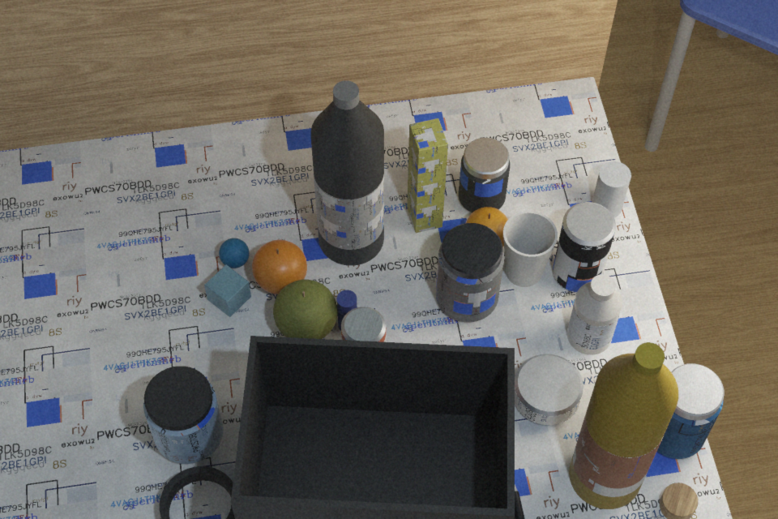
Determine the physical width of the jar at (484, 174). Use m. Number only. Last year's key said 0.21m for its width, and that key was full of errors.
0.06

